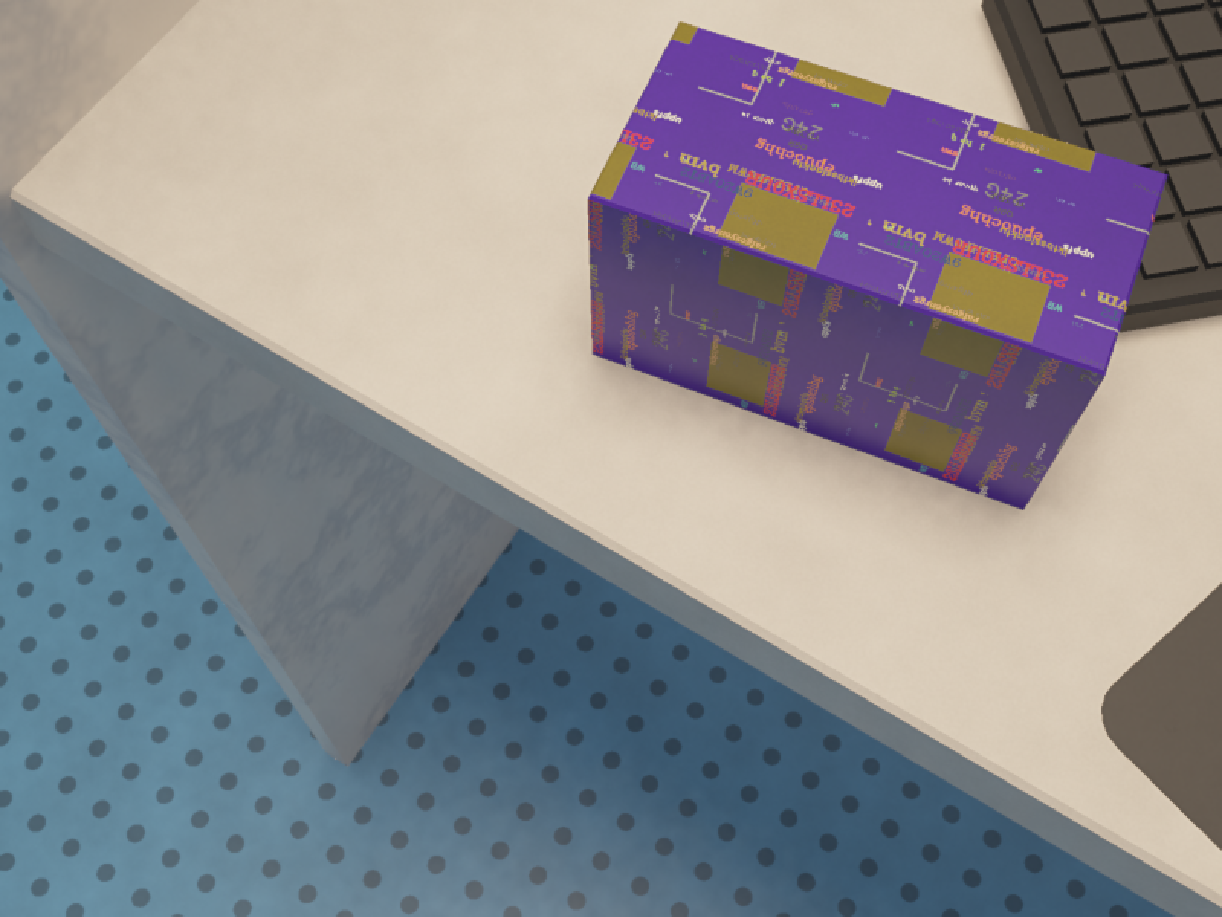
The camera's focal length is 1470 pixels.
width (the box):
5.2 in
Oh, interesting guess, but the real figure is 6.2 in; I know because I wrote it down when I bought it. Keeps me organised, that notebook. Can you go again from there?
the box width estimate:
6.2 in
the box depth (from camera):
16.8 in
